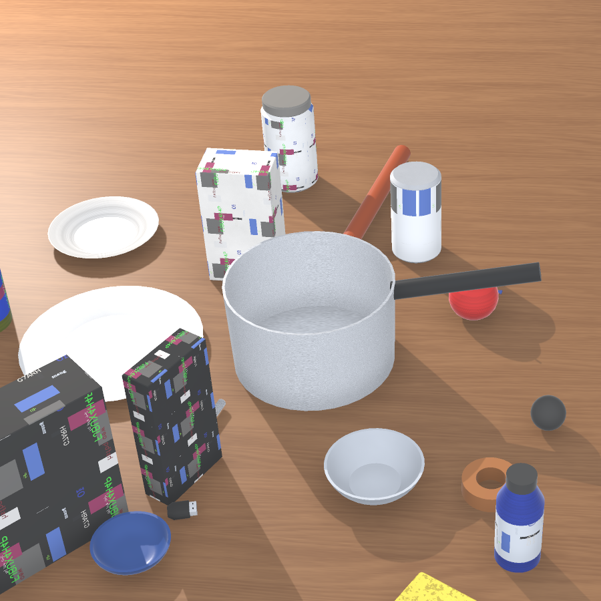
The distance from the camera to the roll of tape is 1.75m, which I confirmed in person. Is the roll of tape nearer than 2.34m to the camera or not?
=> Yes
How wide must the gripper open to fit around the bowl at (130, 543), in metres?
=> 0.1
